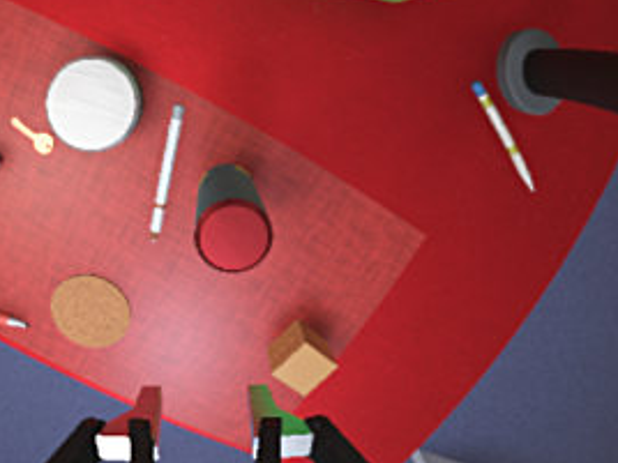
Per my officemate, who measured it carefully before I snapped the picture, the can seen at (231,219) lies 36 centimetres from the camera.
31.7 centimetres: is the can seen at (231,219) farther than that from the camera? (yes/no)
Yes.
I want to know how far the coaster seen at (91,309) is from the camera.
52.2 centimetres.
